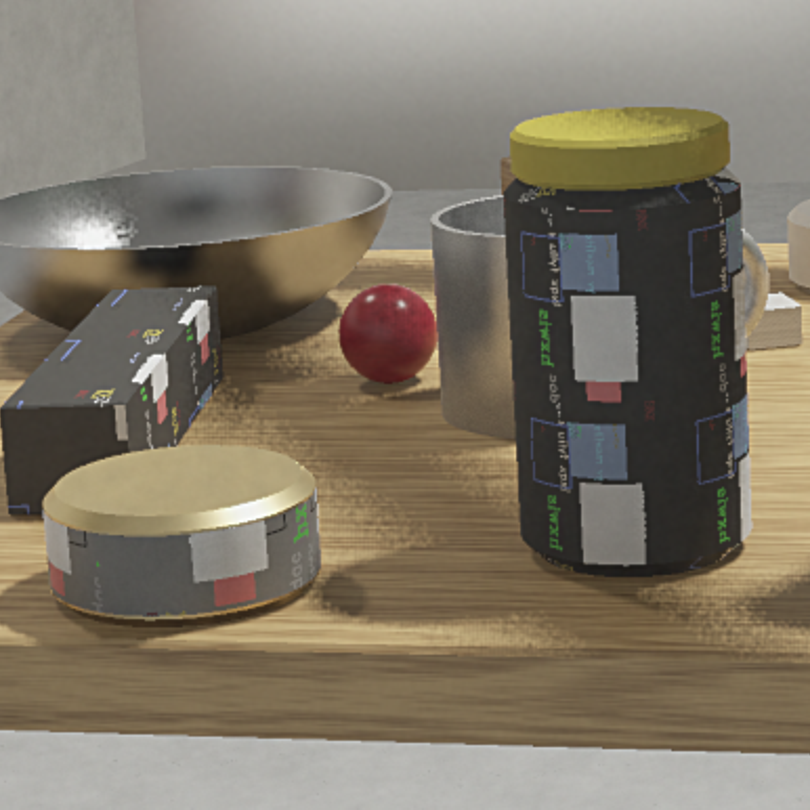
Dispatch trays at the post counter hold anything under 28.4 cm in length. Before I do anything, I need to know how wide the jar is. 7 cm.
